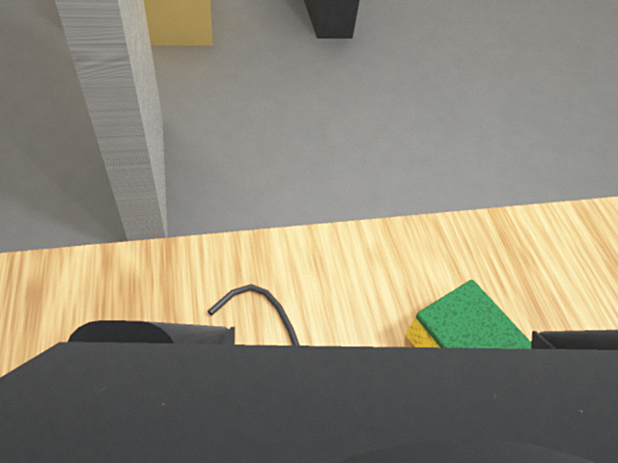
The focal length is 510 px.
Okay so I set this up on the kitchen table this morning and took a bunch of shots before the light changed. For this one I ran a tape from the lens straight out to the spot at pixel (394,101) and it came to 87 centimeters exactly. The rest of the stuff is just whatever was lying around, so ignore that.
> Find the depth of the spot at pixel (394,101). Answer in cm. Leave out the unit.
87
